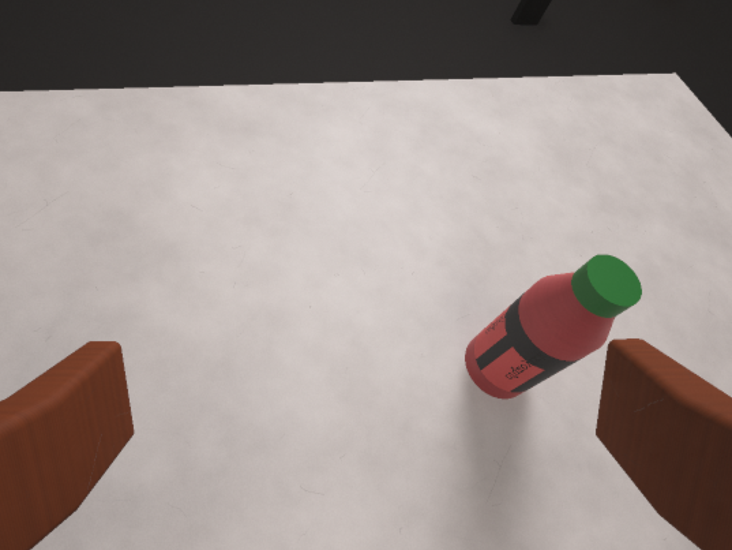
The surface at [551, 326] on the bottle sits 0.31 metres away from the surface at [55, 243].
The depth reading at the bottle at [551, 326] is 0.274 metres.
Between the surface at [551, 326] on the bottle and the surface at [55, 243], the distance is 0.31 metres.
